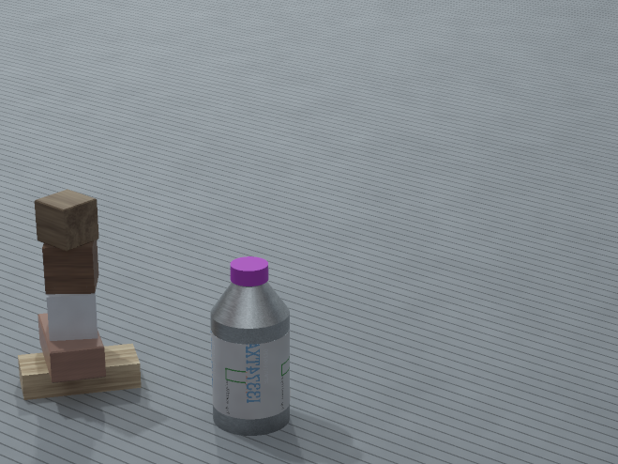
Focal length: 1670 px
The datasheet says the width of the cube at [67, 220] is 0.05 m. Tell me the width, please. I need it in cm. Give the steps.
True size = 5.0 cm (your figure)
There's nothing to calculate: the width is 5.0 cm.
